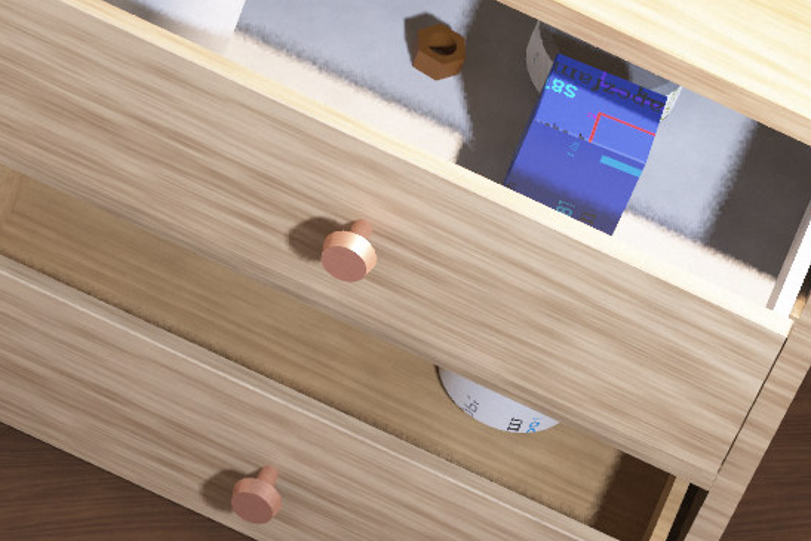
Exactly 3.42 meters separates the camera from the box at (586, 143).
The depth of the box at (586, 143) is 3.42 meters.
